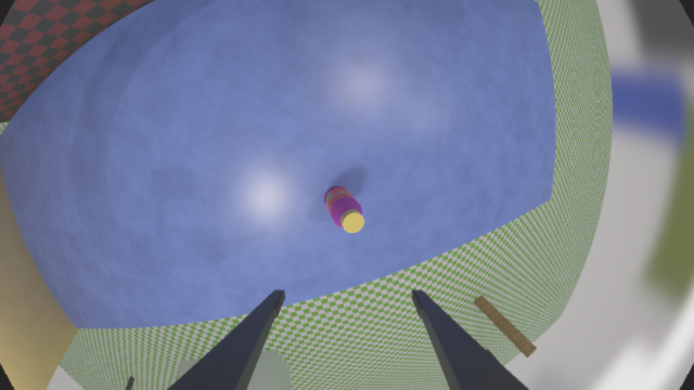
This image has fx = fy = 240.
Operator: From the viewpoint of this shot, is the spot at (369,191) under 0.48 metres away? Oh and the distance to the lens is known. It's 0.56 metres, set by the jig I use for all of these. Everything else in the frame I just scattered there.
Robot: No.
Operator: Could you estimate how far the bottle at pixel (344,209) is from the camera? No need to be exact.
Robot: About 0.43 metres.
